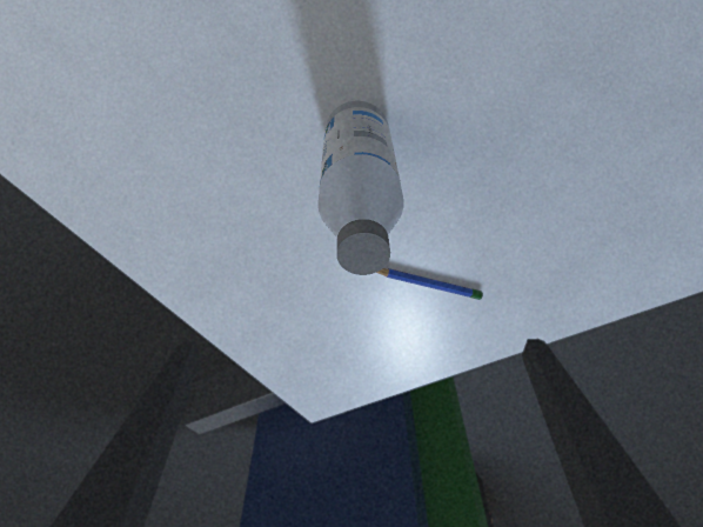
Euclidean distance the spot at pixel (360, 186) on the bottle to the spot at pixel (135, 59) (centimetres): 21
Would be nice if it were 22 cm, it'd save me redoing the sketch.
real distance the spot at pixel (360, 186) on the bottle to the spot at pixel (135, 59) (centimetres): 21
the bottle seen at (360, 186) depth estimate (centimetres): 25
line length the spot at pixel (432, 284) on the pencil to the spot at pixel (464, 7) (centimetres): 26
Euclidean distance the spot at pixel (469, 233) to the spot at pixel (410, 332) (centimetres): 16
